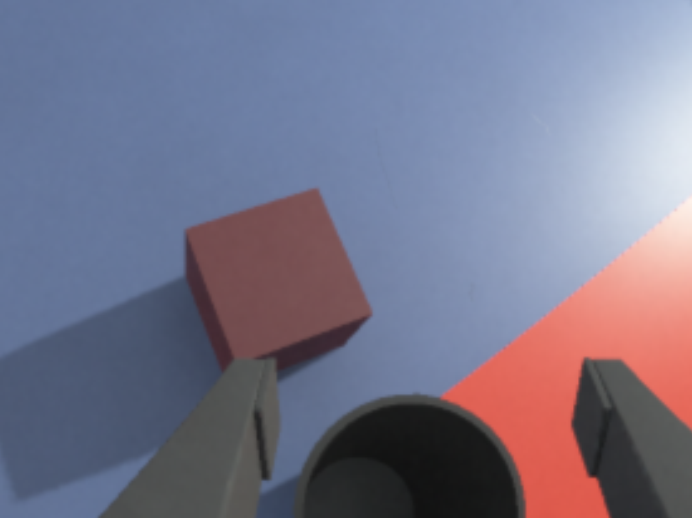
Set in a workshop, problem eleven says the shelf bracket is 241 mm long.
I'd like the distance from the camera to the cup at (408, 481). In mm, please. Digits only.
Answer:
296
